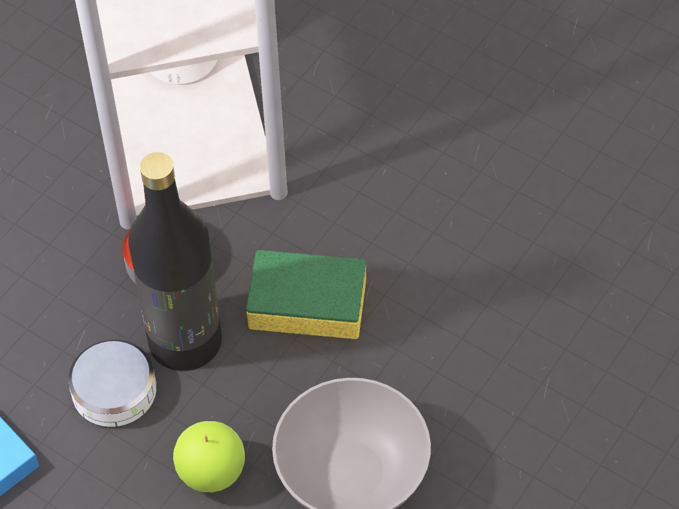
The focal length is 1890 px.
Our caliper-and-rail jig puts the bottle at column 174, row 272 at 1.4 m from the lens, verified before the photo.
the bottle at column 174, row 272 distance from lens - 1.4 m
